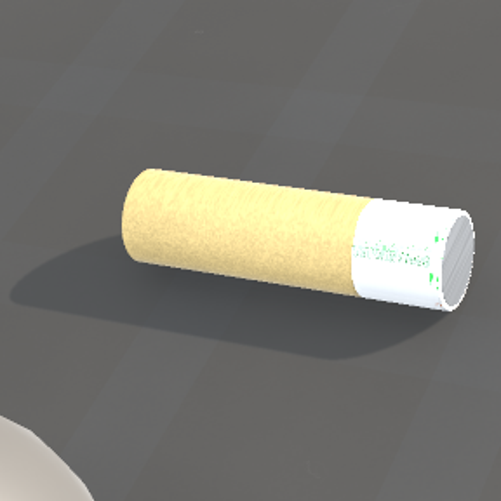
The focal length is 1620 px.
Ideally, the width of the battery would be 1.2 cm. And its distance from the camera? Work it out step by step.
Actual size ~ 1.7 cm
Endpoints: (290, 284), (305, 191)
Size in pixels = sqrt((305 - 290)**2 + (284 - 191)**2) = 94 px
Distance = focal length * actual size / size in pixels = 1620 * 1.7 / 94 = 29.3 cm
